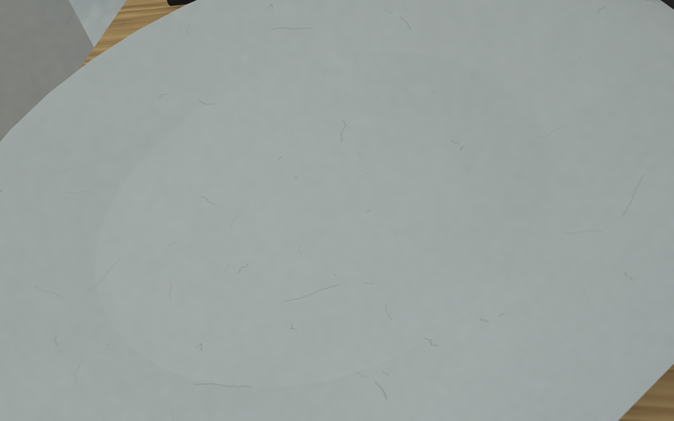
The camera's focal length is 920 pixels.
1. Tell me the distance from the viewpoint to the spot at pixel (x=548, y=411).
The range from the camera to the spot at pixel (x=548, y=411) is 20.6 cm.
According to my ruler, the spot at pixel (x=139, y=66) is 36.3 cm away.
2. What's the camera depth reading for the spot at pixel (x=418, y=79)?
Along the camera's viewing axis, the spot at pixel (x=418, y=79) is 32.4 cm out.
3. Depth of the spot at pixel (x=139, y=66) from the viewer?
The depth of the spot at pixel (x=139, y=66) is 36.3 cm.
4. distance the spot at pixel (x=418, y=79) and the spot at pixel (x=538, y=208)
The 3D distance between the spot at pixel (x=418, y=79) and the spot at pixel (x=538, y=208) comes to 8 cm.
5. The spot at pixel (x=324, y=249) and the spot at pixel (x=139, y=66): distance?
A string stretched from the spot at pixel (x=324, y=249) to the spot at pixel (x=139, y=66) would measure 13.3 cm.
